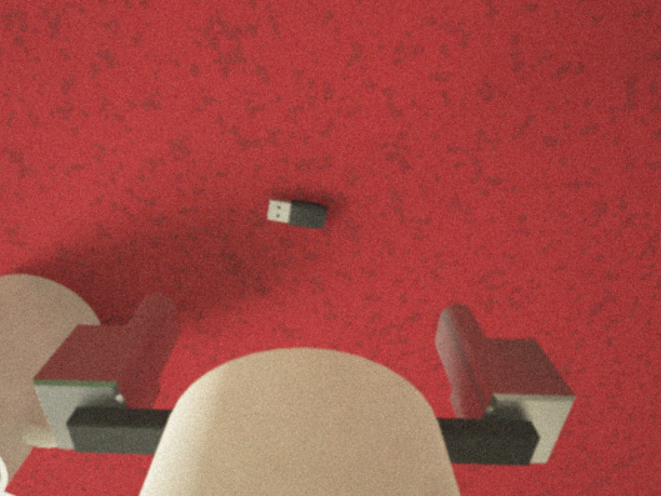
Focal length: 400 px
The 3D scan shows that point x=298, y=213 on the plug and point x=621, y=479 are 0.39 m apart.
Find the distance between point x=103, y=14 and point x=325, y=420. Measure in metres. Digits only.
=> 0.215
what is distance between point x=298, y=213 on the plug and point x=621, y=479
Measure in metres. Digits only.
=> 0.39
